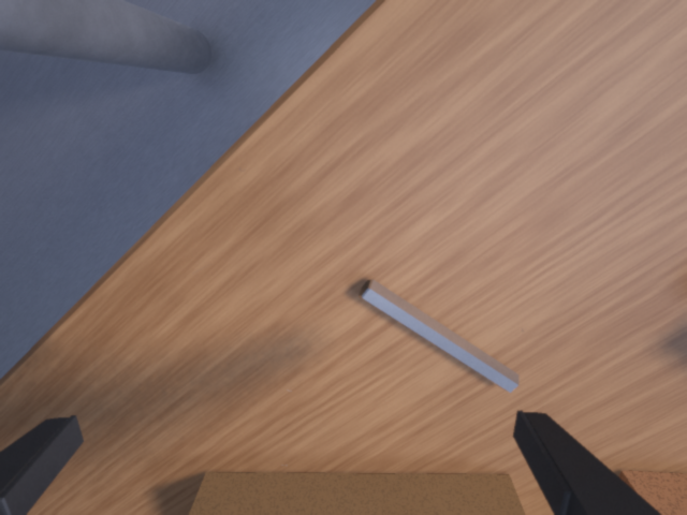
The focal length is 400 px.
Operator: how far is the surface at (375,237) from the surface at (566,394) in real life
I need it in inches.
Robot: 3.8
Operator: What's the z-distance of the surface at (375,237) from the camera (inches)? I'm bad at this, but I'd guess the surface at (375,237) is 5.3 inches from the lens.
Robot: 5.1
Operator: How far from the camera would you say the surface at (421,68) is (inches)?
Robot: 4.4
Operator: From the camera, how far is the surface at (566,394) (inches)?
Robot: 6
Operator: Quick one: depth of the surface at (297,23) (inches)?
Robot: 32.9
